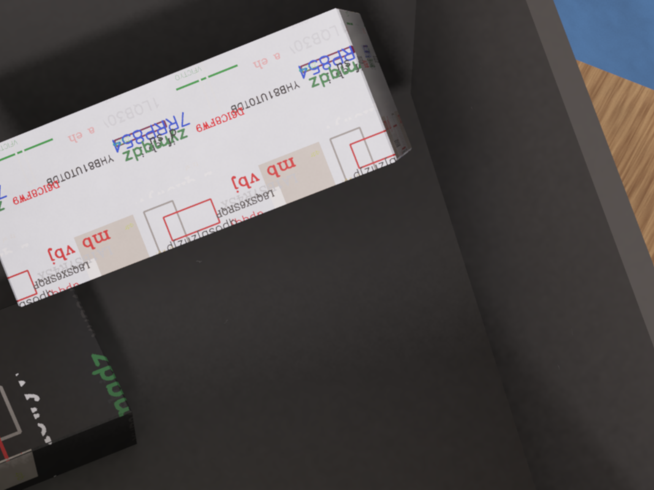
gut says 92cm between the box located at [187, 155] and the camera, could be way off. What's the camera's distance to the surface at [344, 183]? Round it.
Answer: 94cm
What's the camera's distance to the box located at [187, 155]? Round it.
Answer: 79cm
